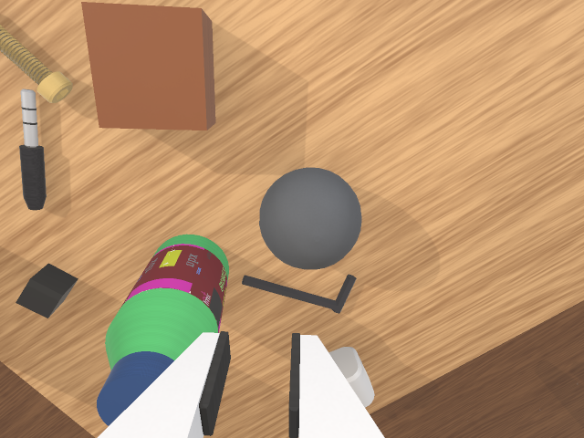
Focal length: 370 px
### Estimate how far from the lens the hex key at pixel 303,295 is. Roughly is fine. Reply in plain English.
The camera is 10in from the hex key at pixel 303,295.

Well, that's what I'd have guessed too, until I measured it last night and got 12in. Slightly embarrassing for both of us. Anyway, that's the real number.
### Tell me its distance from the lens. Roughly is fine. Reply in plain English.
From what you told me, 12in.

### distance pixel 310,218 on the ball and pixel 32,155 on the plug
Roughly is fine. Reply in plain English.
It comes to 8in.

